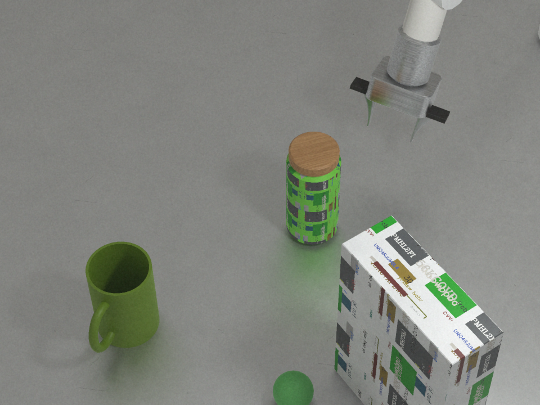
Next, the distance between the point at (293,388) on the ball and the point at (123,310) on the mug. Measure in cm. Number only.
19.5
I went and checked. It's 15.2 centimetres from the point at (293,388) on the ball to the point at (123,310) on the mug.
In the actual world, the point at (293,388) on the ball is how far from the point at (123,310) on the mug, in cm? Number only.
15.2
